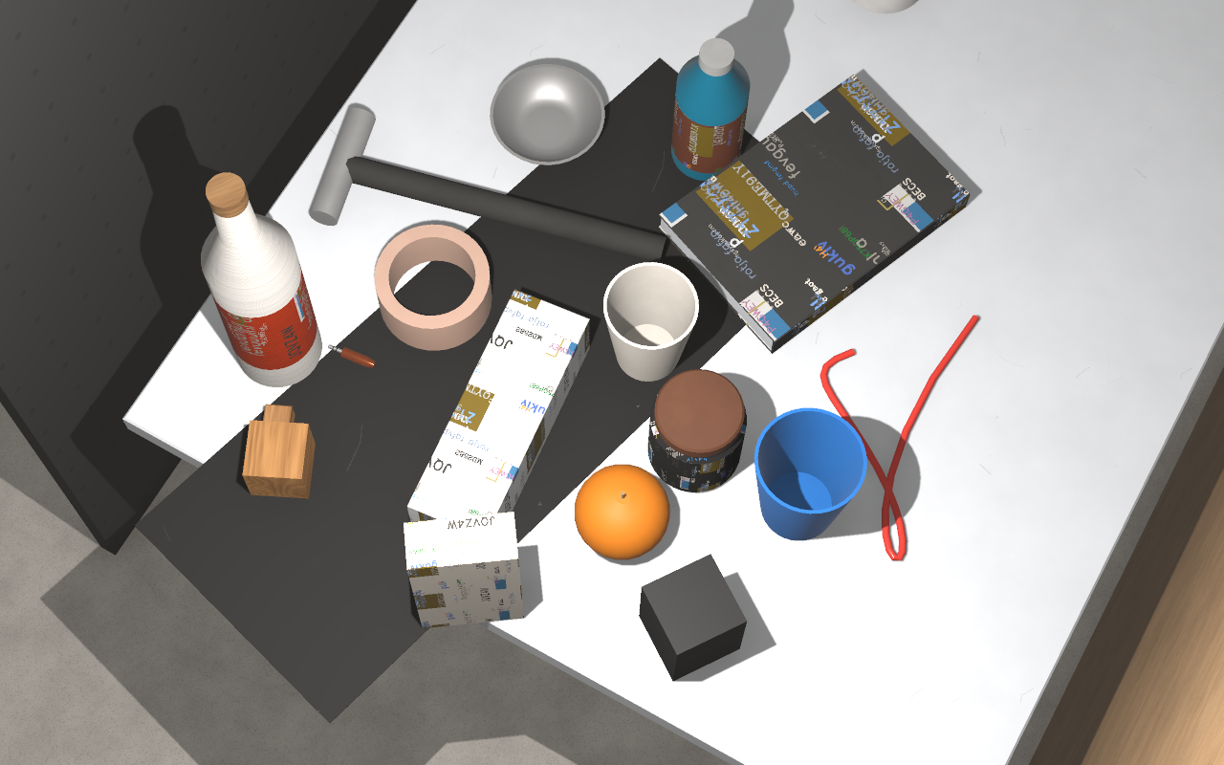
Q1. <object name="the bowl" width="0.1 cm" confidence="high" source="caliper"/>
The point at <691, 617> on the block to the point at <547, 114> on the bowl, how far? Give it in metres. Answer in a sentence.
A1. They're about 0.53 m apart.

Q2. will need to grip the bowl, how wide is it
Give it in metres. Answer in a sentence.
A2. Roughly 0.1 m. The 0.1 cm figure must have the wrong number or unit.

